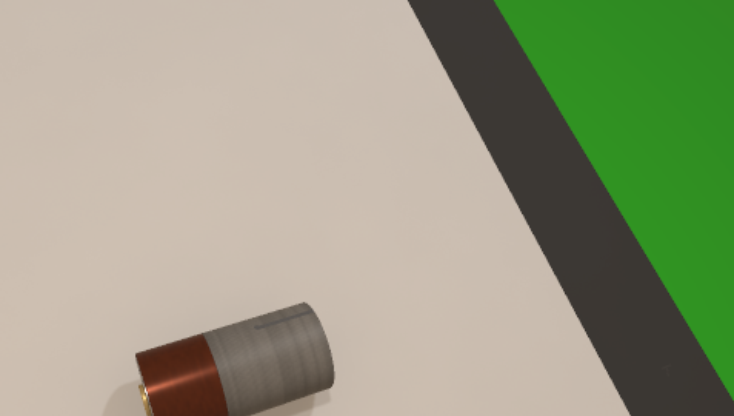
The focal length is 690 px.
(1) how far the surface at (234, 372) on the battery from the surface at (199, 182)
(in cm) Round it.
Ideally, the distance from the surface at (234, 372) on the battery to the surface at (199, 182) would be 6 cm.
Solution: 7 cm
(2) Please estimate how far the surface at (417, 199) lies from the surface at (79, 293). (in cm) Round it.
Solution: 12 cm
